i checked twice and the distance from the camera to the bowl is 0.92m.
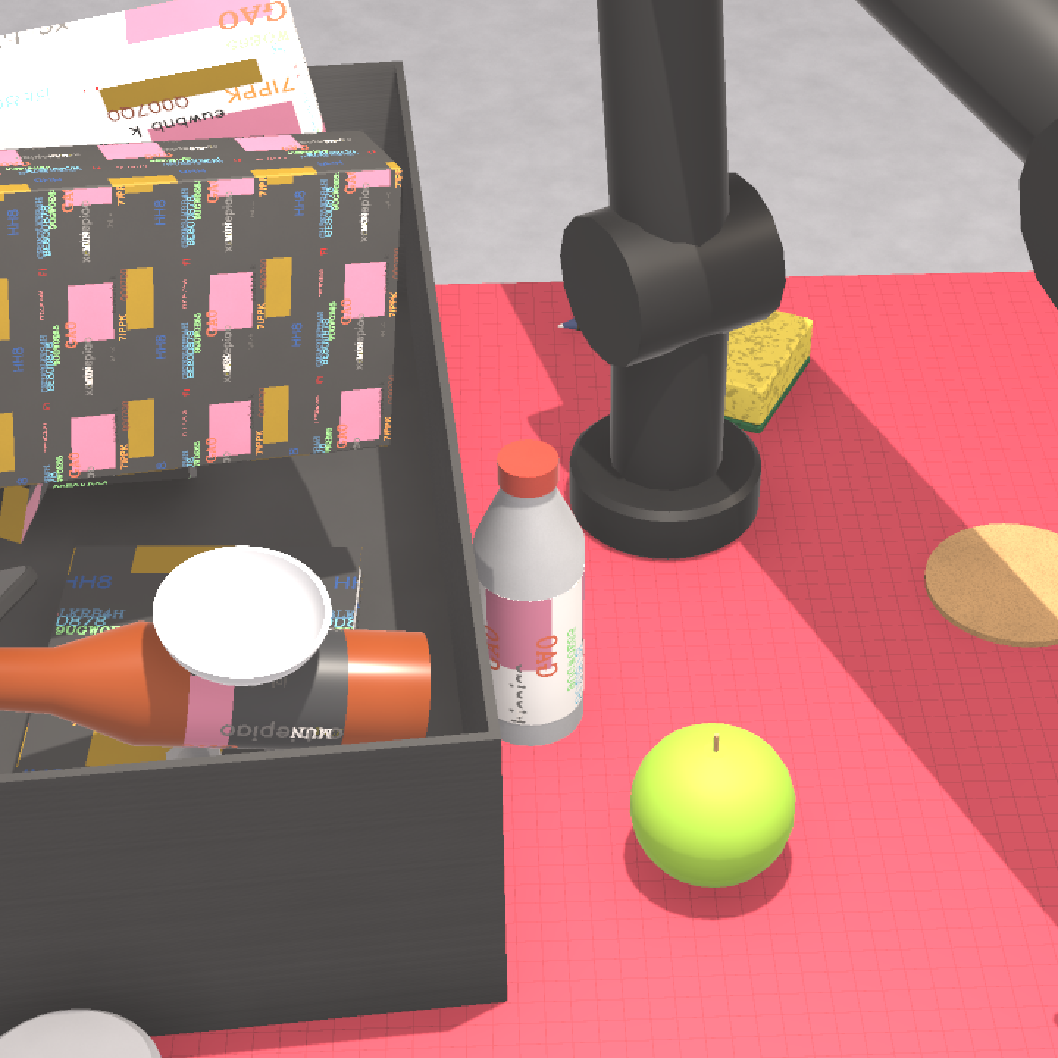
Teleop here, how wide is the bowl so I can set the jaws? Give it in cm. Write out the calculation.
Distance = 92.0 cm, as given
Opposite edges: (153, 615), (329, 615)
Span in the image = 329 - 153 = 176 px
Focal length ≈ 2320 px
Actual span = distance * span in the image / focal length = 92.0 * 176 / 2320 = 7.0 cm
